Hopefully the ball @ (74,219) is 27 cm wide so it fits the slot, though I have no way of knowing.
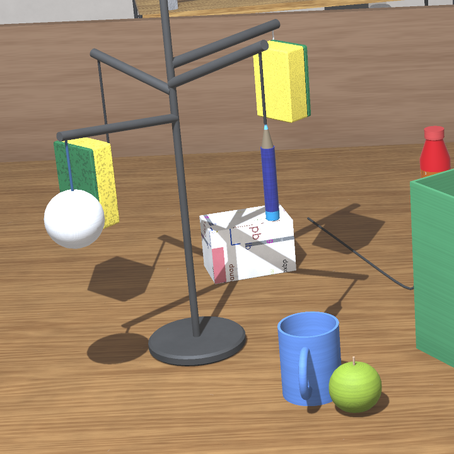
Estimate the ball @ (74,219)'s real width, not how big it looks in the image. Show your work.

Distance from the camera ≈ 157.4 cm
Opposite edges: (44, 218), (104, 218)
Span in the image = 104 − 44 = 60 px
Focal length ≈ 1420 px
Physical span = distance from the camera × span in the image / focal length = 157.4 × 60 / 1420 = 6.7 cm
